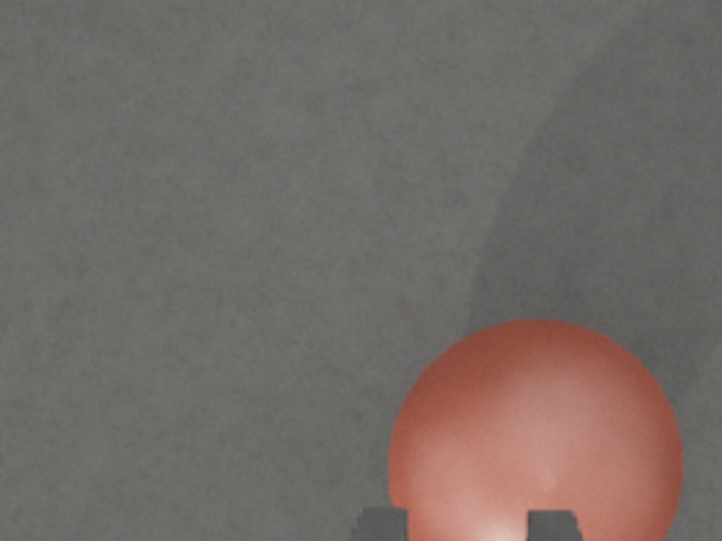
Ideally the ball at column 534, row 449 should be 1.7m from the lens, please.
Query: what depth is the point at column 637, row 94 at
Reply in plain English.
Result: The point at column 637, row 94 has a depth from the camera of 0.173m.
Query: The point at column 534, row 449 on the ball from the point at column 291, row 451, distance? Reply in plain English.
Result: The 3D distance between the point at column 534, row 449 on the ball and the point at column 291, row 451 comes to 0.052m.
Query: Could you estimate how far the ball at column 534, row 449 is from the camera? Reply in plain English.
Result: The ball at column 534, row 449 is at a depth of 0.131m.
